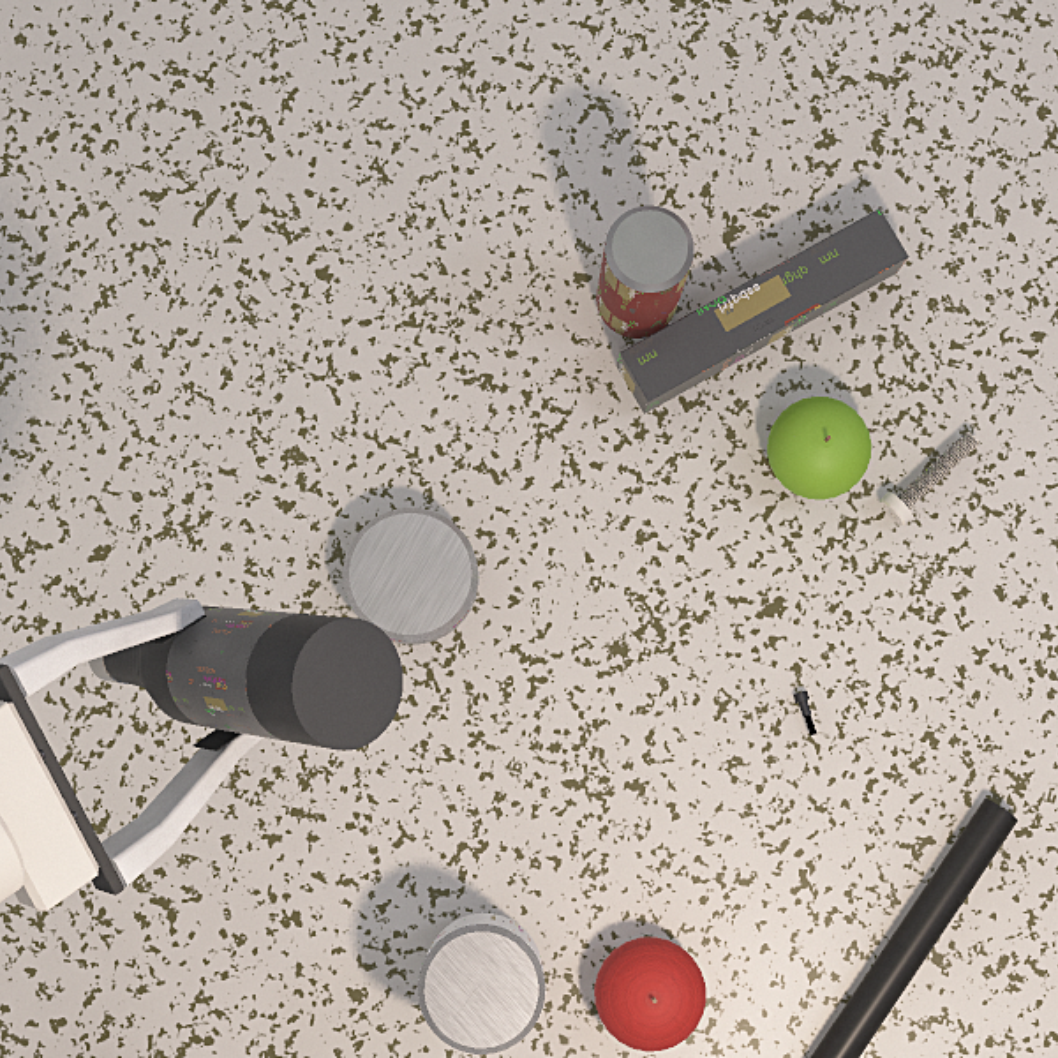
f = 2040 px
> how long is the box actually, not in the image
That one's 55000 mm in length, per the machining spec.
About 196 mm, going by the photo. Is 55000 mm a typo?
